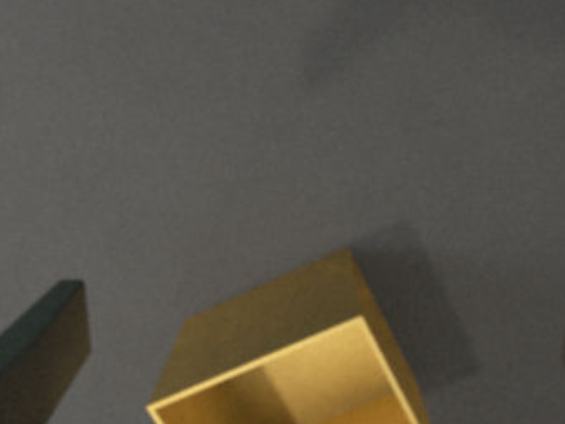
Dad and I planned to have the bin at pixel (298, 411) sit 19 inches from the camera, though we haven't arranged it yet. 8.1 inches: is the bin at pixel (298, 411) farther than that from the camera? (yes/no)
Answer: Yes
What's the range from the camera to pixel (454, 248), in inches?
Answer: 9.9
